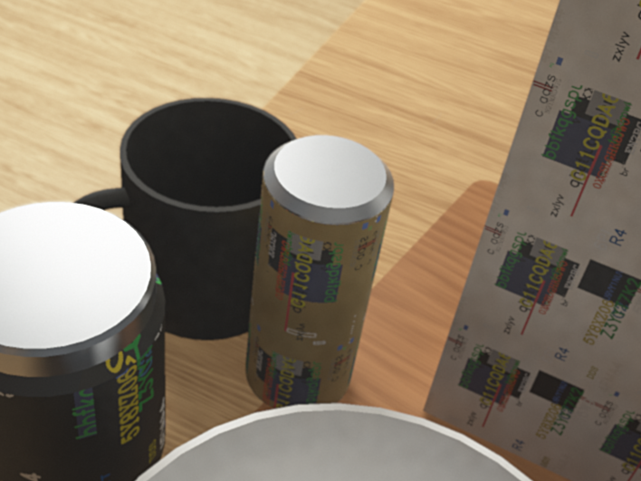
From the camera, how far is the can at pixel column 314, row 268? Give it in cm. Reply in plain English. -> About 36 centimetres.
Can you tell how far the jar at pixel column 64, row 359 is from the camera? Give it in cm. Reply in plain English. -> Approximately 31 centimetres.
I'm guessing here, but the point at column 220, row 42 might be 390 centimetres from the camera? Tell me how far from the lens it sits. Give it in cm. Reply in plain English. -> Roughly 183 centimetres from the viewpoint.
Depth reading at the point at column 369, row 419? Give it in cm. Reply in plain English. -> Close to 35 centimetres.
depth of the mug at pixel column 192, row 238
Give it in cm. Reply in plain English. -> That's 41 centimetres.
